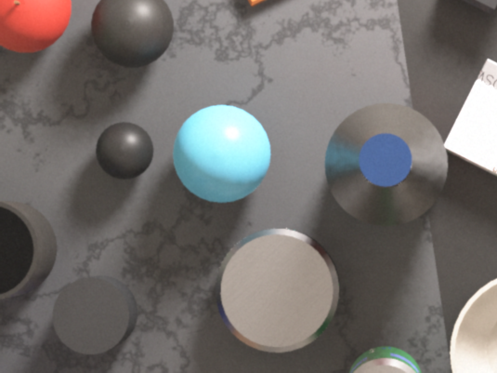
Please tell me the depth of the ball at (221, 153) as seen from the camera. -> About 1.47 meters
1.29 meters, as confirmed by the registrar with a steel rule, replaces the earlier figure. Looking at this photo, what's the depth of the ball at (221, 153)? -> 1.29 meters
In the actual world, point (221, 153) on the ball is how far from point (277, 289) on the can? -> About 0.09 meters
